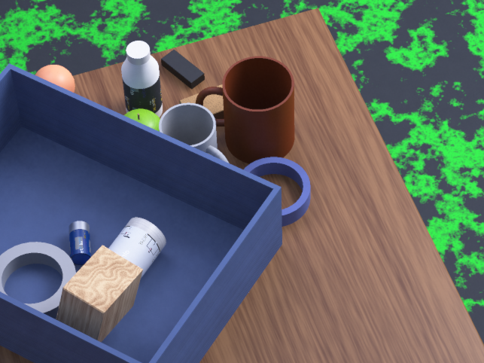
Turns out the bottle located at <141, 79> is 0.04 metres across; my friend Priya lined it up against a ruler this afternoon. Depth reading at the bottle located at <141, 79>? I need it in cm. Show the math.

Real span = 4.0 cm (as stated)
Opposite edges: (123, 81), (159, 77)
Span in pixels = sqrt((159 - 123)**2 + (81 - 77)**2) = 36 px
Focal length ~ 1920 px
Distance = focal length * real span / span in pixels = 1920 * 4.0 / 36 = 213.3 cm
